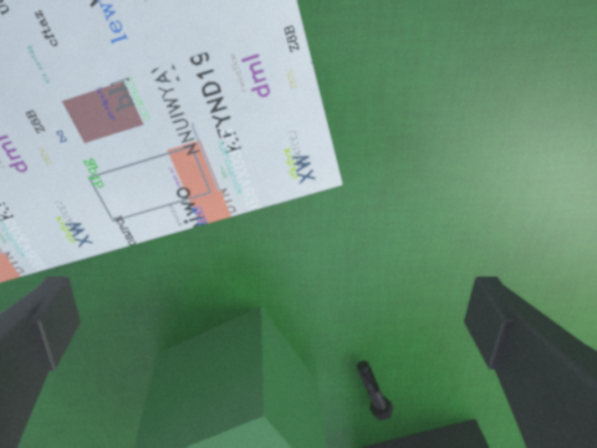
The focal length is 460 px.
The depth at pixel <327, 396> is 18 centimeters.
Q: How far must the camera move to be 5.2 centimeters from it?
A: 12.8 centimeters
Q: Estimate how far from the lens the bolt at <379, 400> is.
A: 17.4 centimeters
